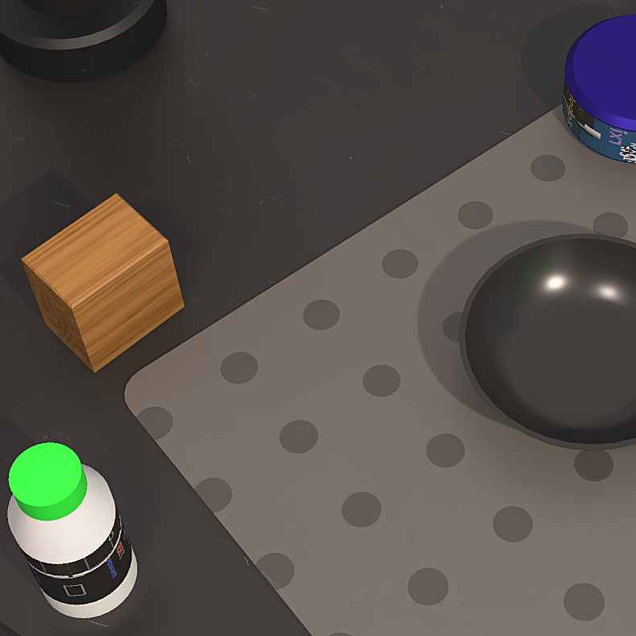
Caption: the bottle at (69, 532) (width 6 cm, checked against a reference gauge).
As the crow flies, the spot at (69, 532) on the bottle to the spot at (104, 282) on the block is 19 cm.
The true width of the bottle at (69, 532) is 6 cm.
